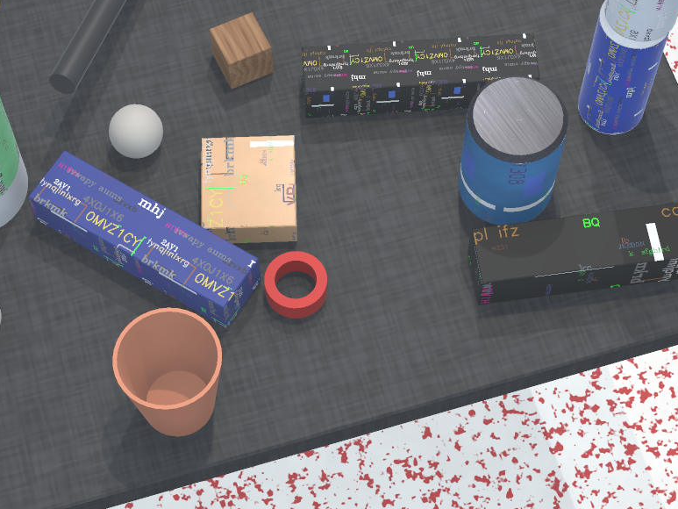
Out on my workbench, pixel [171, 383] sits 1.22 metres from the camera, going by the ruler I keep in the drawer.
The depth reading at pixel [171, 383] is 1.22 metres.
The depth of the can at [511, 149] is 1.18 metres.
